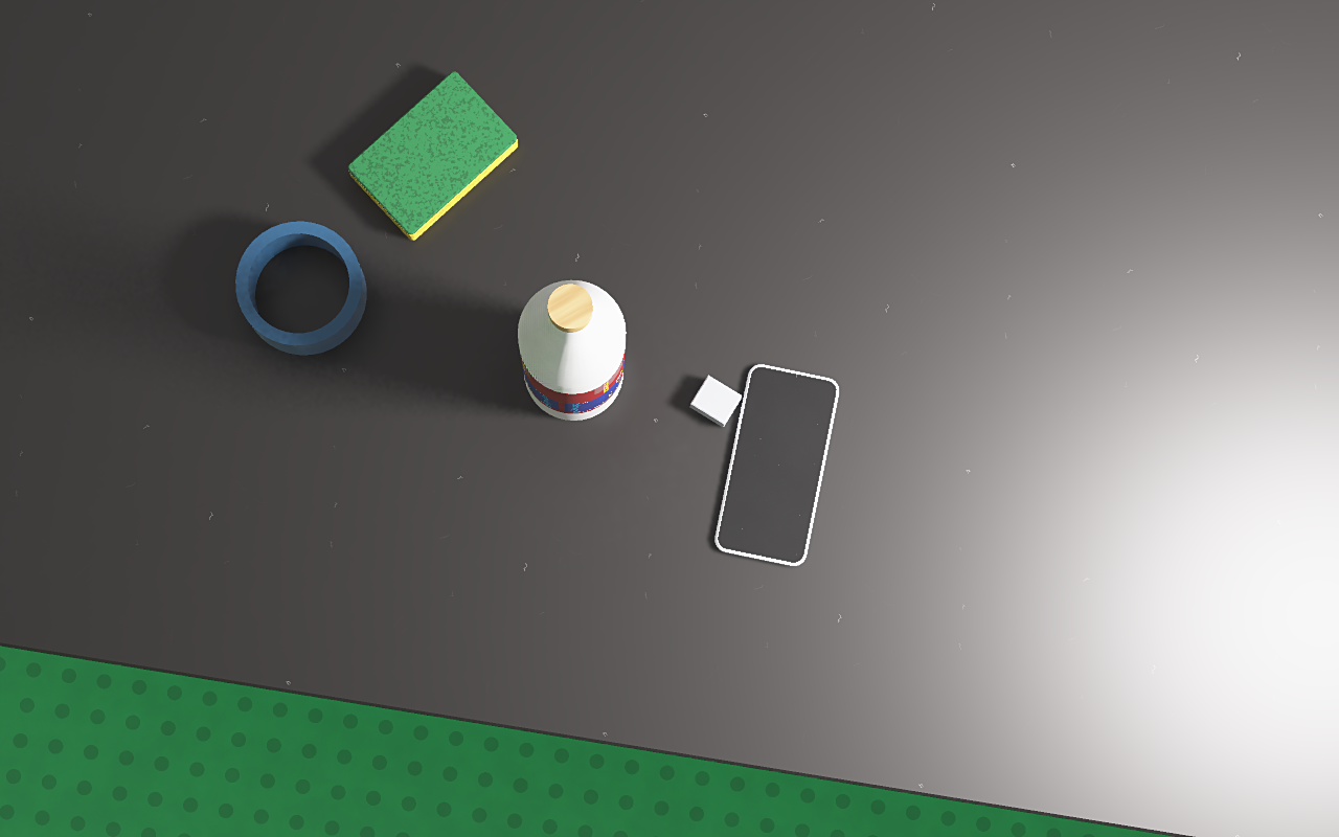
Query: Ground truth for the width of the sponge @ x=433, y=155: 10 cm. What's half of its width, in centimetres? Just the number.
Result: 5
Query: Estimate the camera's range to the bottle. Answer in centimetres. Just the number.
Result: 264
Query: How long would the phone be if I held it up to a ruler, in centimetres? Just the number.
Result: 19
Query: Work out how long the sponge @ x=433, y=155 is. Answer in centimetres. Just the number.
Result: 15
